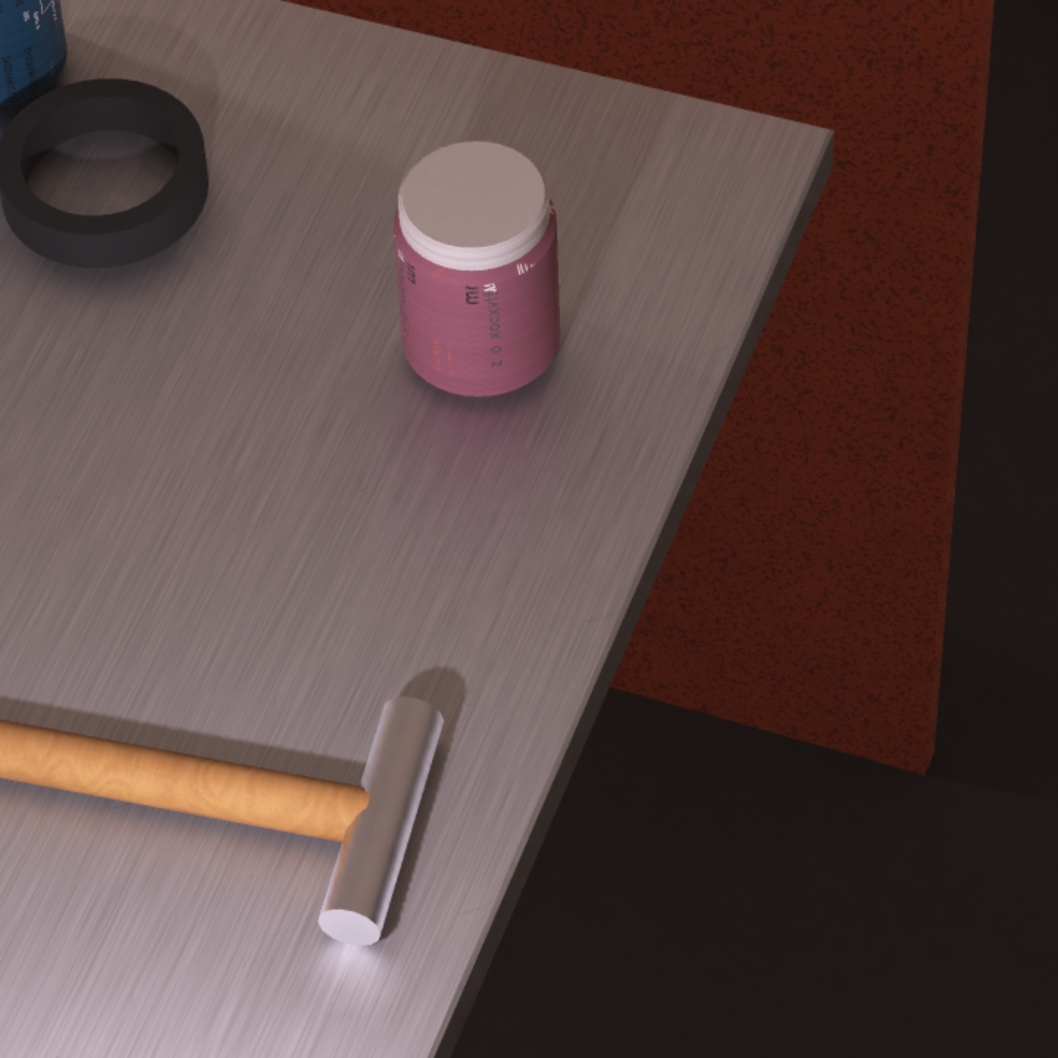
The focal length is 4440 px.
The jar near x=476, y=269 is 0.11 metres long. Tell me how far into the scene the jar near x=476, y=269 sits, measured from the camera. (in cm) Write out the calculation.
Real span = 11.0 cm (as stated)
Opposite edges: (471, 141), (482, 395)
Span in the image = √((482 - 471)² + (395 - 141)²) = 254 px
Distance = focal length × real span / span in the image = 4440 × 11.0 / 254 = 192.3 cm
